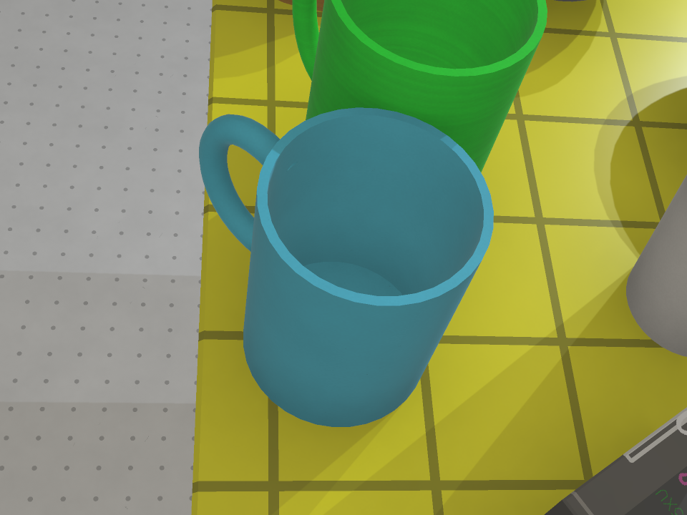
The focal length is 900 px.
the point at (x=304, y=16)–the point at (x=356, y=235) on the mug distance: 9.3 cm
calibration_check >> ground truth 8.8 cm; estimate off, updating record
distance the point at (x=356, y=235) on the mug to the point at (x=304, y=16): 8.8 cm
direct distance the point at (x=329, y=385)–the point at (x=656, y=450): 10.3 cm
